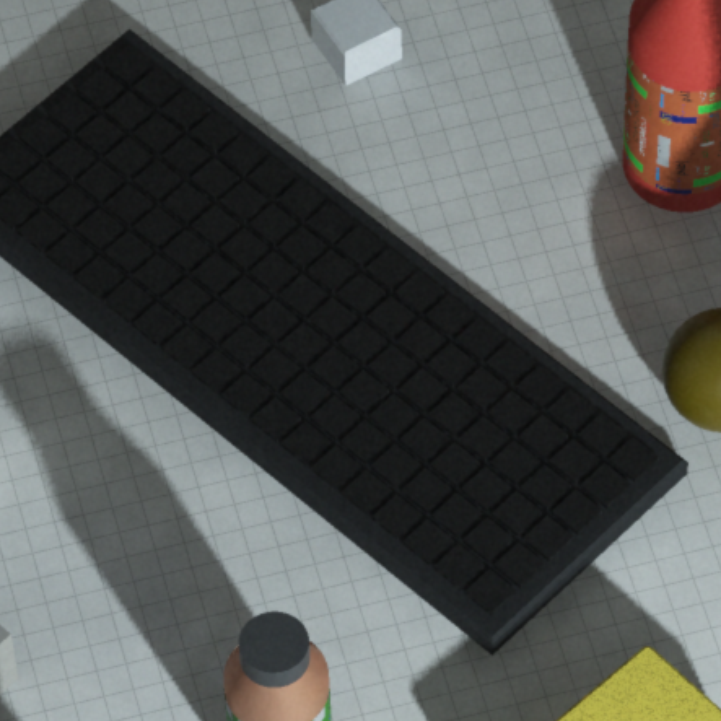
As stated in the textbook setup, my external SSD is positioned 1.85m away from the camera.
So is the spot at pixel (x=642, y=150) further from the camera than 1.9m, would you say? yes
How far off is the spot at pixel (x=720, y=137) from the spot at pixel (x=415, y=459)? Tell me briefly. I'd say 0.21m.
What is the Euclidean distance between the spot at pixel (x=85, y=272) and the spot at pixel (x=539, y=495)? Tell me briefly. They're about 0.24m apart.
